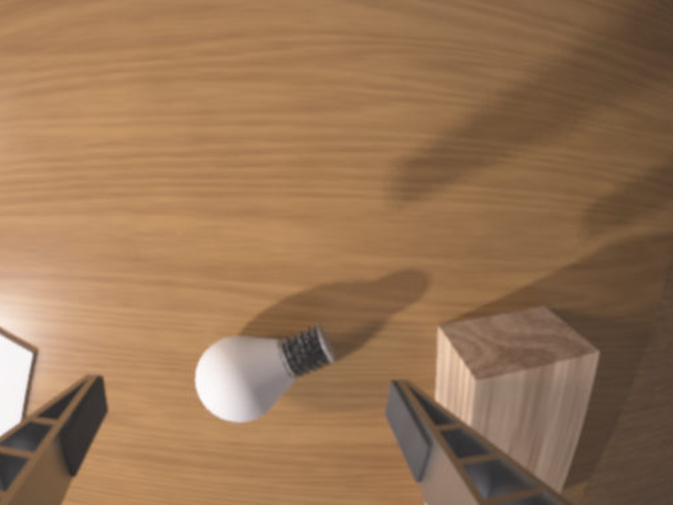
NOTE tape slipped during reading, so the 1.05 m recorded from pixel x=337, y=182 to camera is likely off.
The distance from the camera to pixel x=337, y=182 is 0.16 m.
